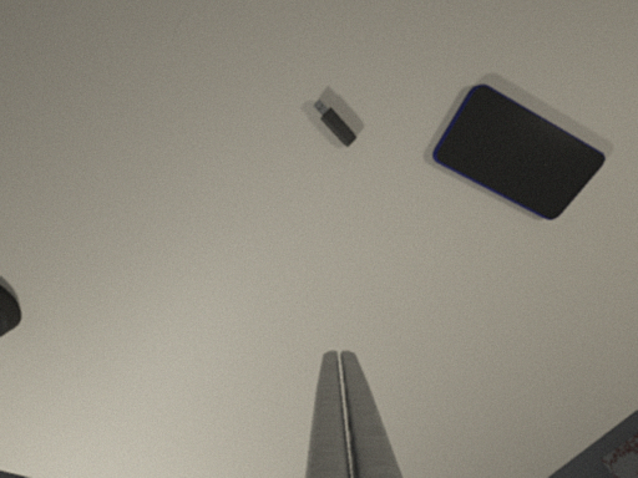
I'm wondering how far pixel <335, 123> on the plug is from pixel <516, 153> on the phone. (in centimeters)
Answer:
17.5
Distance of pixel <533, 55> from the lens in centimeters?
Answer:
23.4
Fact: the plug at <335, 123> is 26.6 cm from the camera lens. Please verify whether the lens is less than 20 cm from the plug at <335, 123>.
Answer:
No
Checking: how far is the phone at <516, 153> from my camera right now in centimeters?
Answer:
27.5
